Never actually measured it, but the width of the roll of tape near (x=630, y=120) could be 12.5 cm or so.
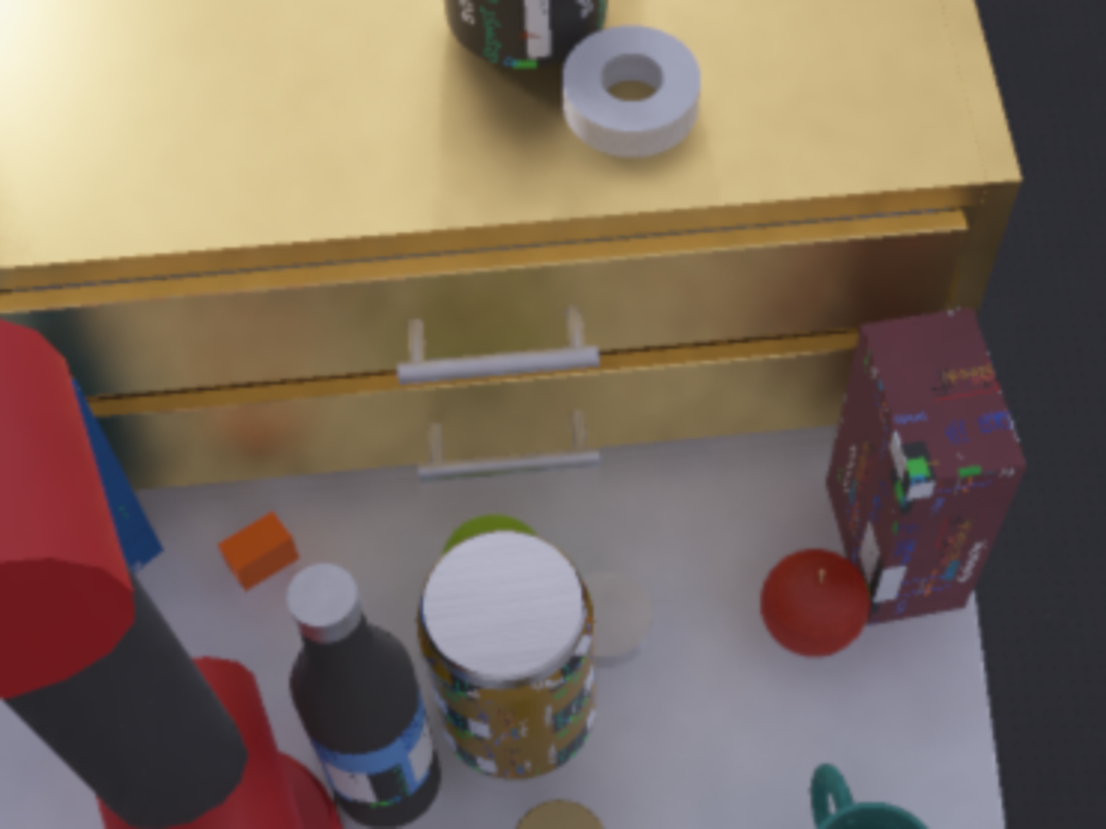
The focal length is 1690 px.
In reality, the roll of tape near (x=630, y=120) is 6.7 cm wide.
